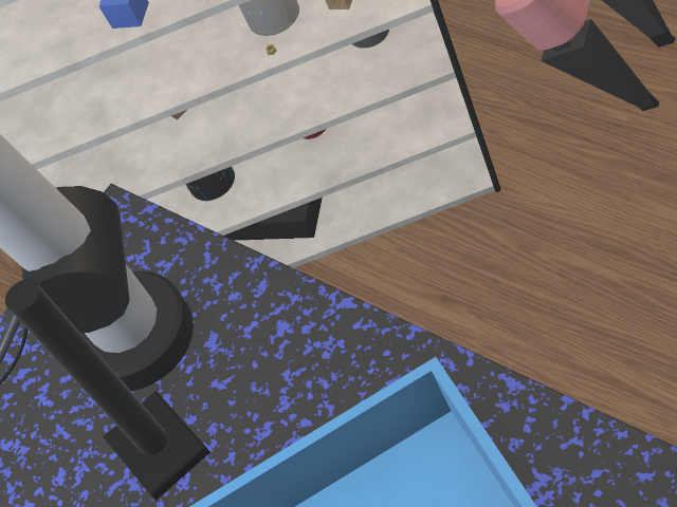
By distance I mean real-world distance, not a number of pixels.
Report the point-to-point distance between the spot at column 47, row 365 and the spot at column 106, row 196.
~21.1 centimetres
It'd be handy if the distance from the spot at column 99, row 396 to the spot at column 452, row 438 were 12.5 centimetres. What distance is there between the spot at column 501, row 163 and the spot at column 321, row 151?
~29.2 centimetres
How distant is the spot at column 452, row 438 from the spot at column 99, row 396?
~29.7 centimetres
